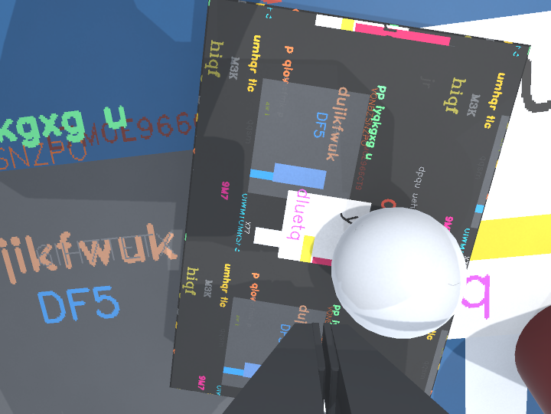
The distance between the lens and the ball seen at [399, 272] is 10 cm.
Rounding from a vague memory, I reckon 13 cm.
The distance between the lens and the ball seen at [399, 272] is 10 cm.
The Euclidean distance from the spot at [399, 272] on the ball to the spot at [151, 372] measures 14 cm.
